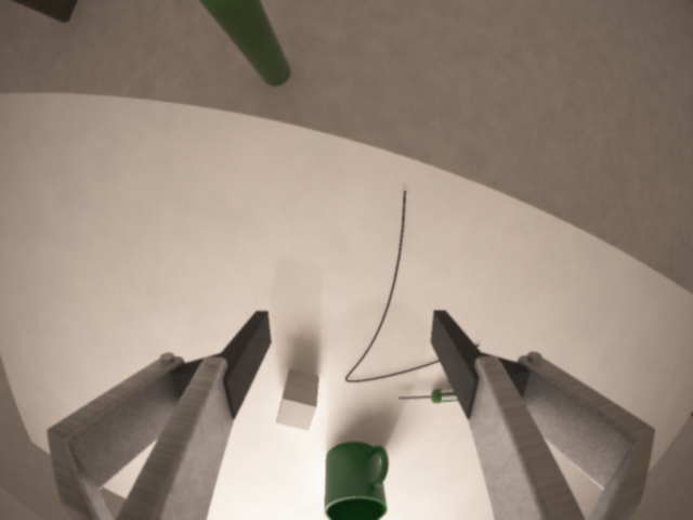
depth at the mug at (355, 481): 32.8 cm
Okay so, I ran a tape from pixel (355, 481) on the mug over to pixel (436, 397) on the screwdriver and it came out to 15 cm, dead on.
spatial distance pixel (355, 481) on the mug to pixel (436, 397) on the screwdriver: 15 cm
